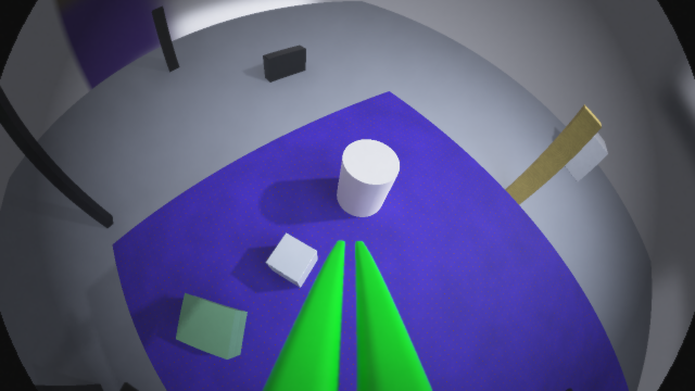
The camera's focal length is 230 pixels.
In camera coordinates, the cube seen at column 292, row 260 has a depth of 20.5 cm.
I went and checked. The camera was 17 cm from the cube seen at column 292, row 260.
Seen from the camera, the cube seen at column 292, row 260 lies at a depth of 17 cm.
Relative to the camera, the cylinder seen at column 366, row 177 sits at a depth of 18.2 cm.
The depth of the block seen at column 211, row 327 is 13 cm.
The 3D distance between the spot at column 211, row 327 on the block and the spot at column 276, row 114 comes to 134 cm.
